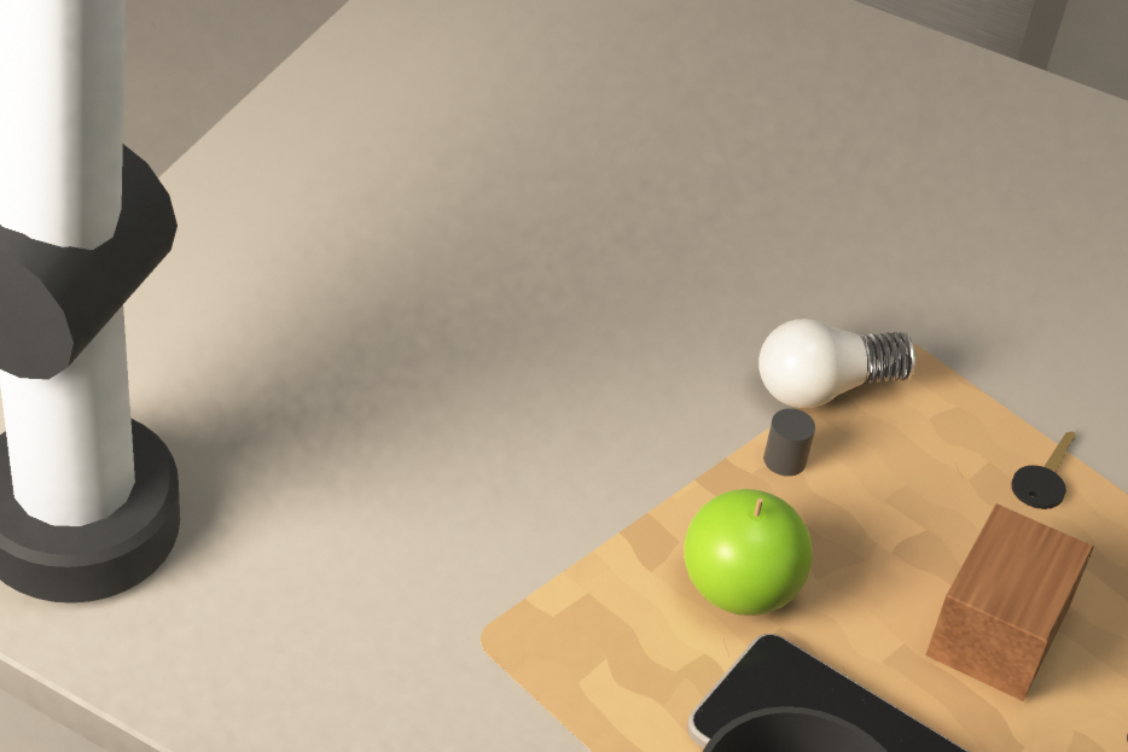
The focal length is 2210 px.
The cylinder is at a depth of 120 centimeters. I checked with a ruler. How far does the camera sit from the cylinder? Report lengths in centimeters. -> 120 centimeters.
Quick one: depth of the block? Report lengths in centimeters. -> 109.5 centimeters.
